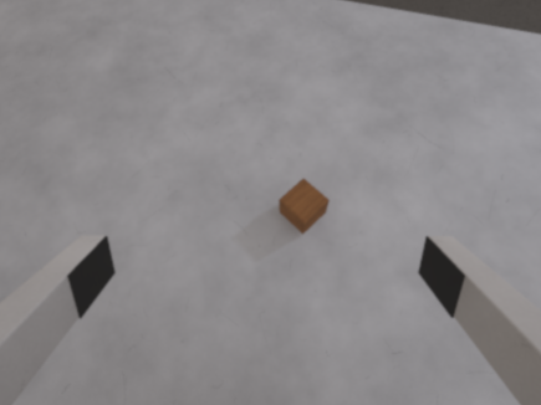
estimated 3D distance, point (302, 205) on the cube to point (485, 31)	331 mm
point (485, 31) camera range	376 mm
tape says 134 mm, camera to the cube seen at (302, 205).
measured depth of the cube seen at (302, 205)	134 mm
